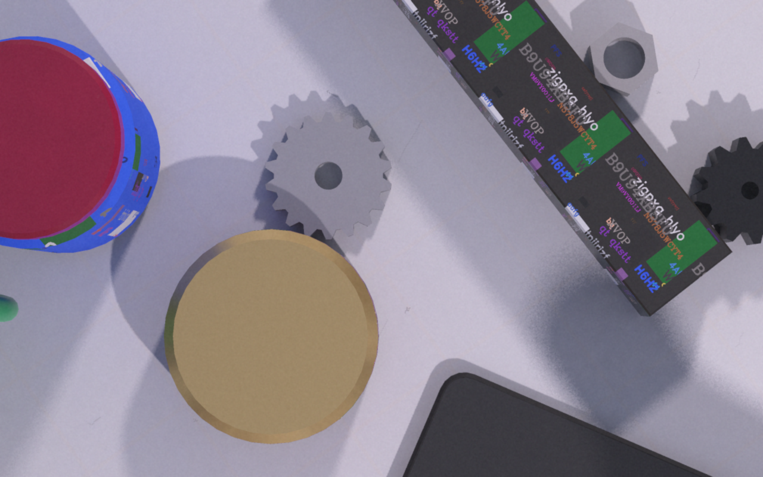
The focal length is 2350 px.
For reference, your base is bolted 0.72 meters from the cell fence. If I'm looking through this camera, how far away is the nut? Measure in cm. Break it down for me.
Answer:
True span ≈ 2.8 cm
Edge pixels: (597, 79), (652, 35)
Apparent span = √((652 − 597)² + (79 − 35)²) = 70 px
Depth = focal length × true span / apparent span = 2350 × 2.8 / 70 = 94.0 cm
